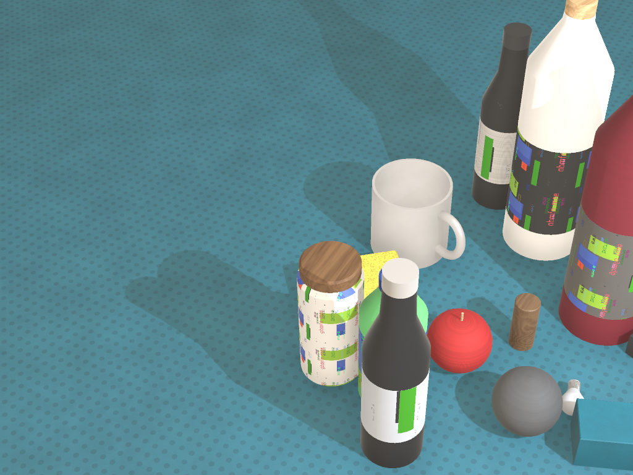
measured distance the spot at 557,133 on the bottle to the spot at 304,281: 31 centimetres
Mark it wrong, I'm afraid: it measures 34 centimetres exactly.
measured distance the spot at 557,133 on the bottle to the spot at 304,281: 34 centimetres
